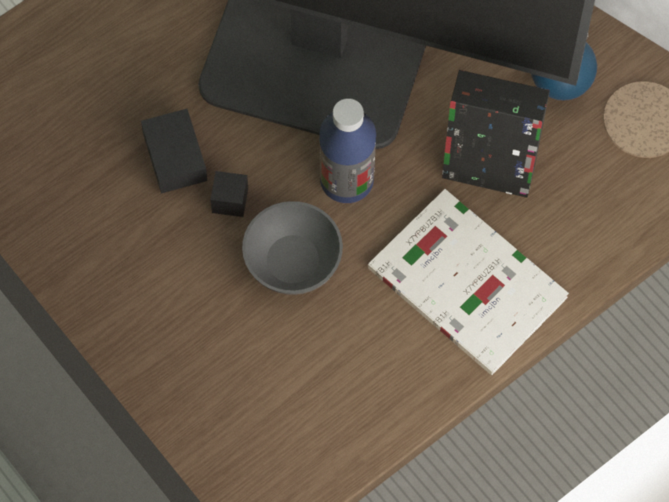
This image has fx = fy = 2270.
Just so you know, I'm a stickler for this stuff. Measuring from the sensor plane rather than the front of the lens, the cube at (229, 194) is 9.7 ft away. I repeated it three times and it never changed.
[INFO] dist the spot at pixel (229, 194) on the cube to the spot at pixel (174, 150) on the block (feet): 0.3
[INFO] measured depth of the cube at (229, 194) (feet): 9.7
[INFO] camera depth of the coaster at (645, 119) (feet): 10
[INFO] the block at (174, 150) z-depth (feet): 9.8
